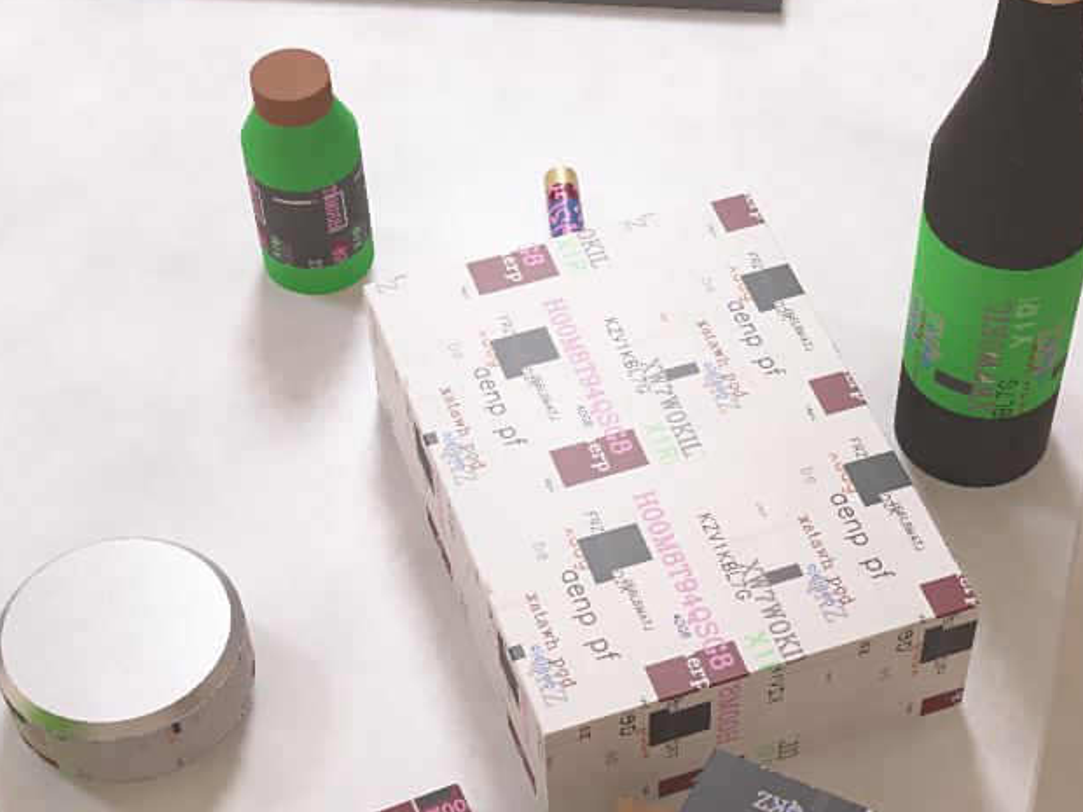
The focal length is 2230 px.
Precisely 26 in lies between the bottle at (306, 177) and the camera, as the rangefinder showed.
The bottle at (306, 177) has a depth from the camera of 26 in.
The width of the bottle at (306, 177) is 1.3 in.
